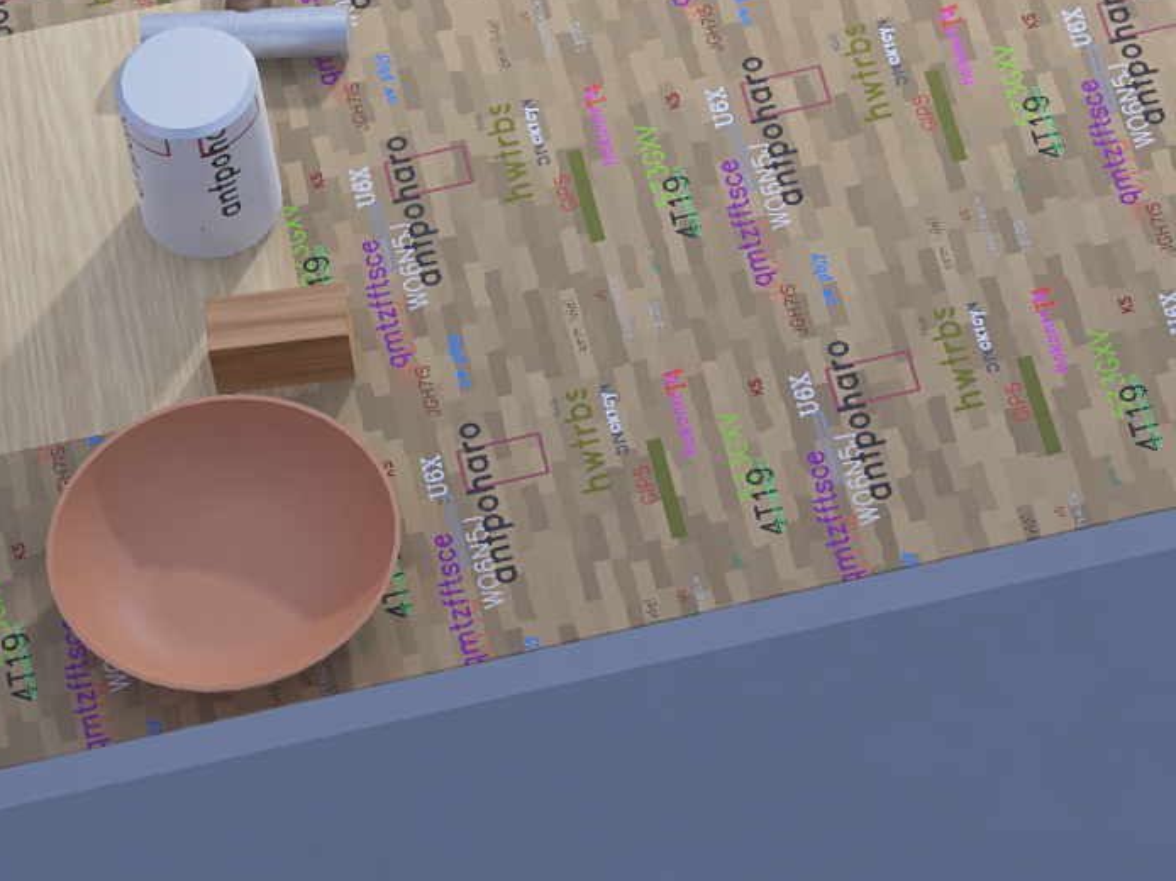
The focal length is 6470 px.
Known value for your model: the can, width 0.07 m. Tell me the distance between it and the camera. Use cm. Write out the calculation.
Real size ≈ 7.0 cm (as stated)
Edge pixels: (129, 158), (268, 127)
Size in pixels = √((268 − 129)² + (158 − 127)²) = 142 px
Distance from the camera = focal length × real size ÷ size in pixels = 6470 × 7.0 ÷ 142 = 318.9 cm
